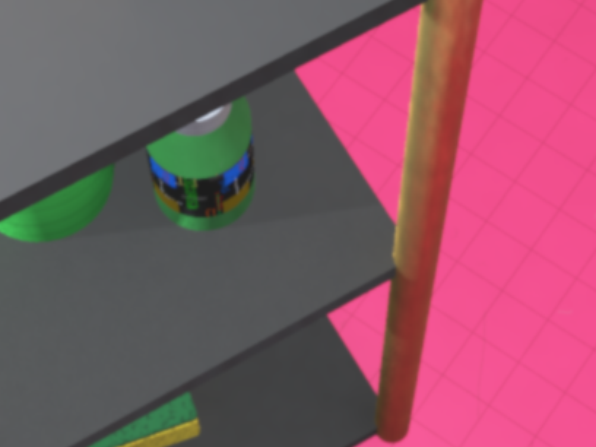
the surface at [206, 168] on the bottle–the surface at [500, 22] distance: 43.6 centimeters
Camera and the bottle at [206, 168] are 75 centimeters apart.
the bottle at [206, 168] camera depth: 75 centimeters
